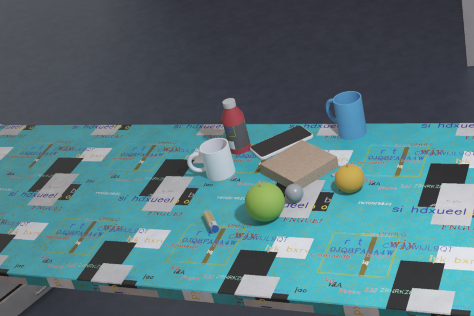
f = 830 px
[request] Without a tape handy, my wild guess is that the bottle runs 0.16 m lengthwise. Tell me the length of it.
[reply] Roughly 0.14 m
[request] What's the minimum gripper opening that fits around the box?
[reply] Roughly 0.13 m
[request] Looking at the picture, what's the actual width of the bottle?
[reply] Roughly 0.05 m
